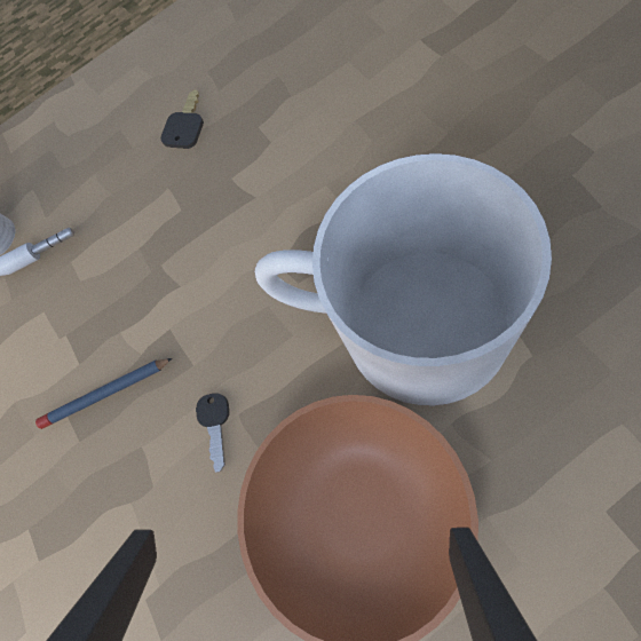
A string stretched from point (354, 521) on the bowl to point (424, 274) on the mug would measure 5.3 inches.
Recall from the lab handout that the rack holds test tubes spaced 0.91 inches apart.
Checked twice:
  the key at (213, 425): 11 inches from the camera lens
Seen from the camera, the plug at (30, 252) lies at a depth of 13.2 inches.
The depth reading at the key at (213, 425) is 11 inches.
